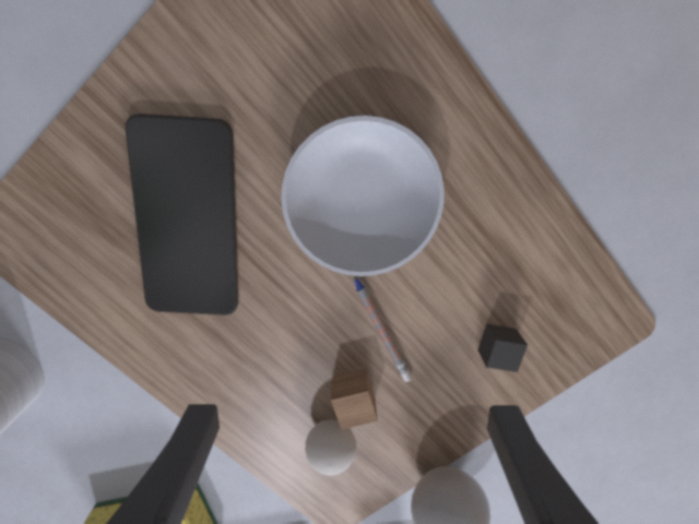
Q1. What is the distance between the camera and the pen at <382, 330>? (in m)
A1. 0.347 m

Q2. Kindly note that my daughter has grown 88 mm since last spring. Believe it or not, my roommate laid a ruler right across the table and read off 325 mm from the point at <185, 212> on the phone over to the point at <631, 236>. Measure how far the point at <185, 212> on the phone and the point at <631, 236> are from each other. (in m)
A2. 0.325 m

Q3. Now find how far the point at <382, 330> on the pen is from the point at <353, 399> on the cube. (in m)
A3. 0.057 m

